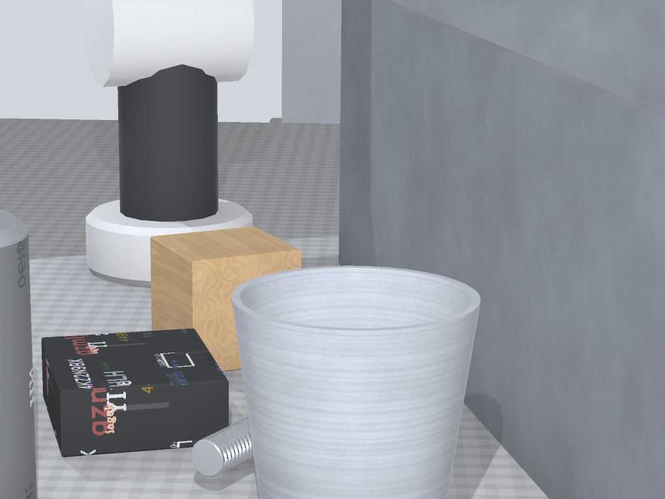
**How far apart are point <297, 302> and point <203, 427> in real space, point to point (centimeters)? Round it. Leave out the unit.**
13

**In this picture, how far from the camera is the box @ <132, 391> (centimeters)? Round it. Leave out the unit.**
76

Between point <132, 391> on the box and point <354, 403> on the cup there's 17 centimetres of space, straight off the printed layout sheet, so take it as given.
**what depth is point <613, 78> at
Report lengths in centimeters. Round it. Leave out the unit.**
101

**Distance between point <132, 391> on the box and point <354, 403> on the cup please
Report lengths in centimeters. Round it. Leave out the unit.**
17

